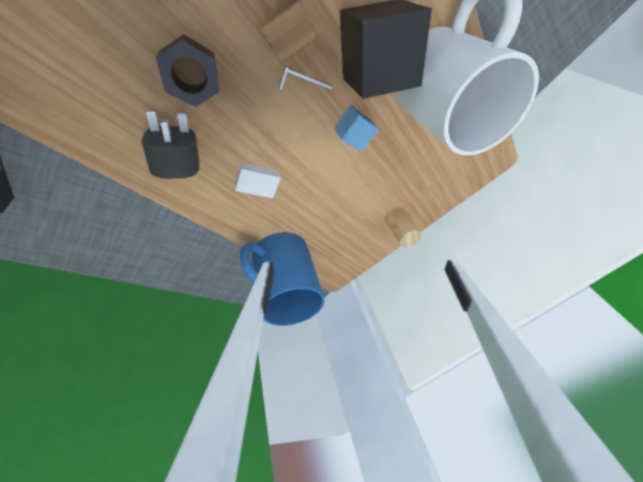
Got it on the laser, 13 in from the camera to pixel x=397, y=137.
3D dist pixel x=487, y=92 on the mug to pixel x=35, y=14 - 13.6 in
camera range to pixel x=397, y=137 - 13 in
